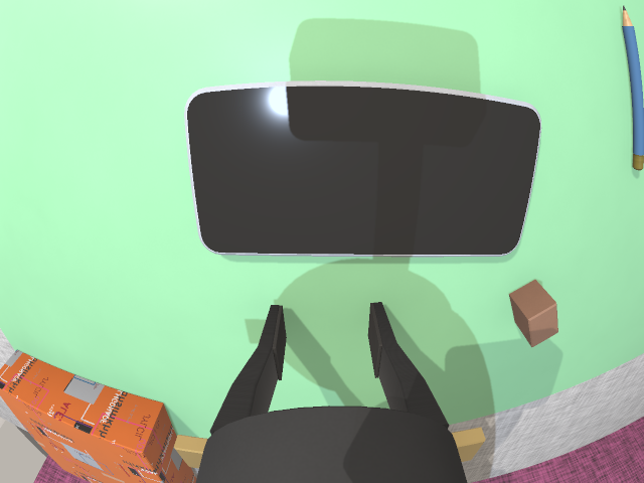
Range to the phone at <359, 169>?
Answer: roughly 0.116m
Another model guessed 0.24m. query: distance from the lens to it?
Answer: roughly 0.116m
